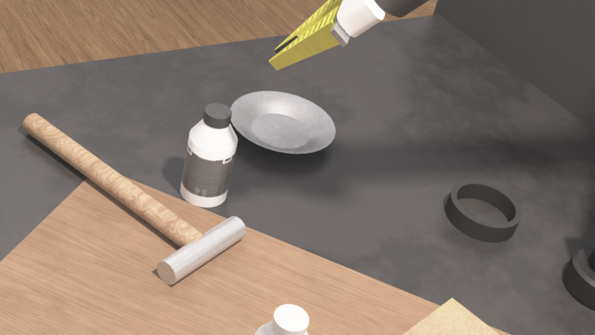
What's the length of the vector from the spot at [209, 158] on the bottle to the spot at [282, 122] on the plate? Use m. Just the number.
0.226
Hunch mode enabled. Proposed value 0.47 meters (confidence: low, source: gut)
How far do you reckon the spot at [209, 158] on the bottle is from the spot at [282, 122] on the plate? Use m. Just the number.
0.226
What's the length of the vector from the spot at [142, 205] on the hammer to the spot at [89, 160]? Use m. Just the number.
0.091
